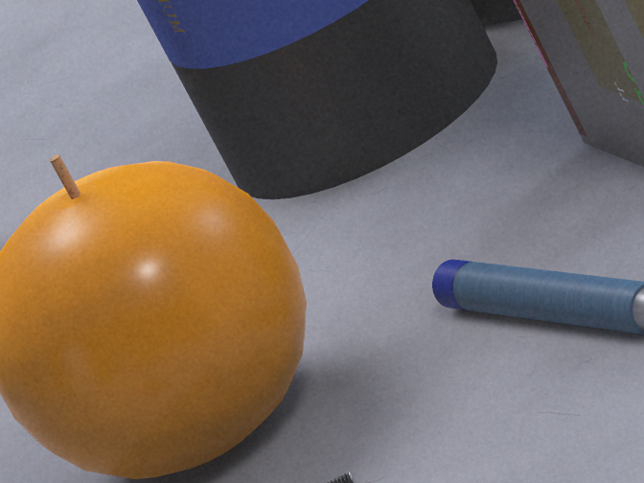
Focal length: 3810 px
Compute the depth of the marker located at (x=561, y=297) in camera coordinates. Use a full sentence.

The range from the camera to the marker located at (x=561, y=297) is 82.1 cm.

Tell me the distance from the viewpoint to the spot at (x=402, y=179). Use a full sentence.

In camera coordinates, the spot at (x=402, y=179) has a depth of 94.6 cm.

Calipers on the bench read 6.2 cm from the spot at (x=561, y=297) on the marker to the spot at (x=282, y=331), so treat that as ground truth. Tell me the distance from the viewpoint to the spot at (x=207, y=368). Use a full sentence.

The camera is separated from the spot at (x=207, y=368) by 82.2 cm.

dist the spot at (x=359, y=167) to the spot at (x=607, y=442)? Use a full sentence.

The segment joining the spot at (x=359, y=167) and the spot at (x=607, y=442) has a length of 20.1 cm.

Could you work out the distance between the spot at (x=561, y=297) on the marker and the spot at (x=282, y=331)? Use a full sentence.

Taking depth into account, the spot at (x=561, y=297) on the marker and the spot at (x=282, y=331) are 6.2 cm apart.

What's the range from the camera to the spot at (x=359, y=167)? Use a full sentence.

Measured from the camera, the spot at (x=359, y=167) is 96.1 cm away.

